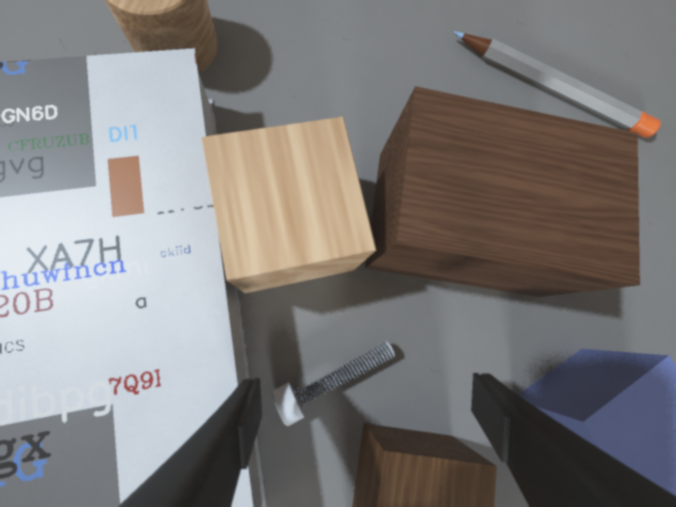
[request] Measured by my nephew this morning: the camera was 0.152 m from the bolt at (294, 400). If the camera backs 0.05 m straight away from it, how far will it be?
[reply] 0.202 m
